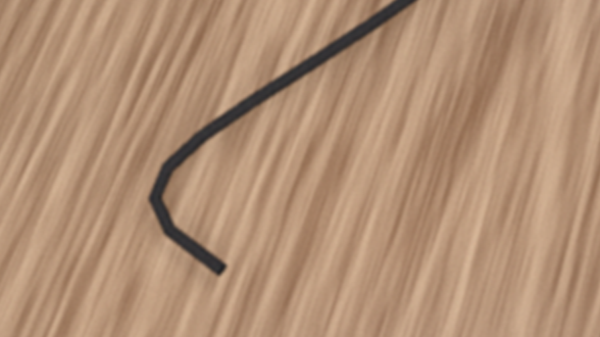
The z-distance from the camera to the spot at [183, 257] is 23 cm.
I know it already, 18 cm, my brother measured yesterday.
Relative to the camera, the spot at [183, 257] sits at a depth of 18 cm.
